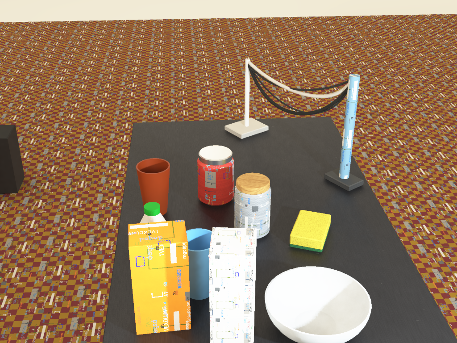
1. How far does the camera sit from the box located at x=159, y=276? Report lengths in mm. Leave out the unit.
976
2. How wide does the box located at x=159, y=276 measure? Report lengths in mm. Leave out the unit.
91
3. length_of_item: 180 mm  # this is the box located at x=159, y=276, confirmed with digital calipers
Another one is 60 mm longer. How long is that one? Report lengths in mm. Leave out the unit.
240
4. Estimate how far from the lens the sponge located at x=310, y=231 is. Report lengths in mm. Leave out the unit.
1176
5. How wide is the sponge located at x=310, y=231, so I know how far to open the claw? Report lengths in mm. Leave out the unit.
67
